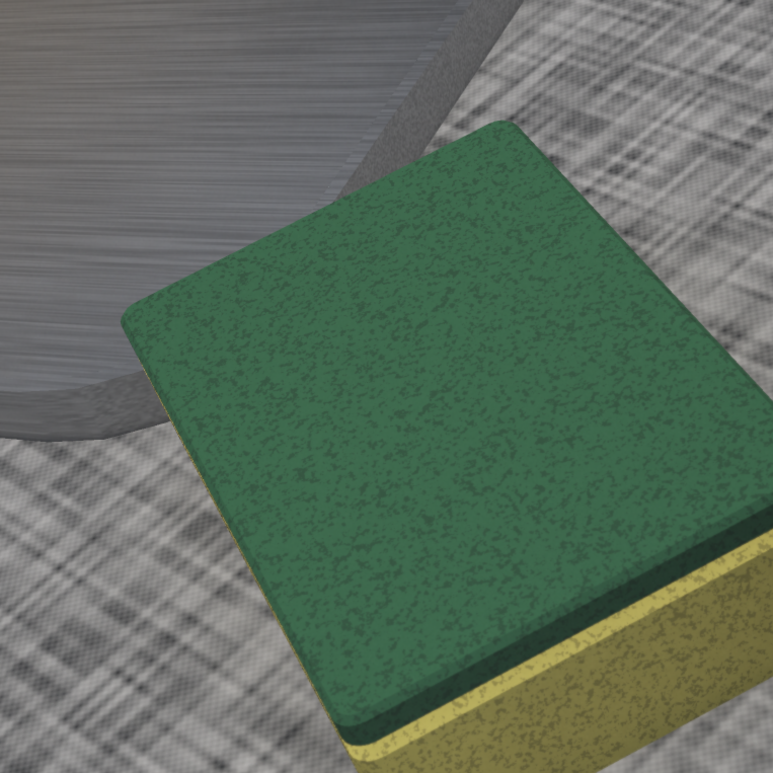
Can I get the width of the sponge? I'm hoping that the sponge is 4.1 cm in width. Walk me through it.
Depth: about 33.0 cm
Edges: (263, 593), (723, 347)
Apparent span = sqrt((723 - 263)^2 + (593 - 347)^2) = 522 px
Focal length: about 2380 px
Real span = depth * apparent span / focal length = 33.0 * 522 / 2380 = 7.2 cm
